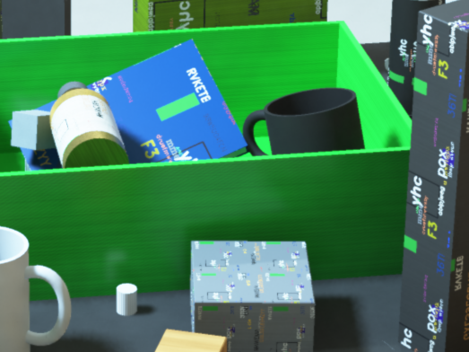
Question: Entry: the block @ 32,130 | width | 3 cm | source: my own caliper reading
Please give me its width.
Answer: 3 cm

